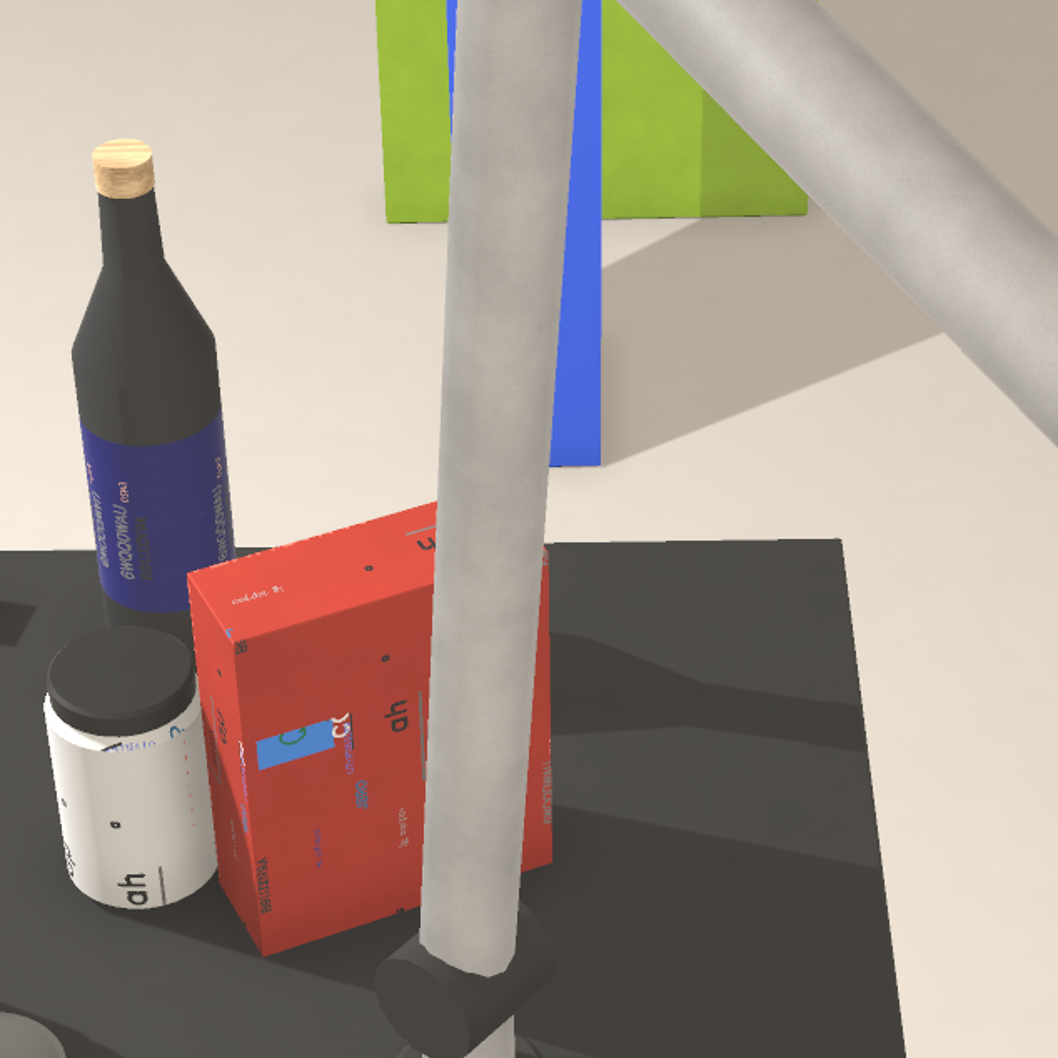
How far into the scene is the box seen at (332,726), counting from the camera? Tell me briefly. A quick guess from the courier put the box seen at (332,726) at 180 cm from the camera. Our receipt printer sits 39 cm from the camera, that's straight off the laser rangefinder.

That's 152 cm.

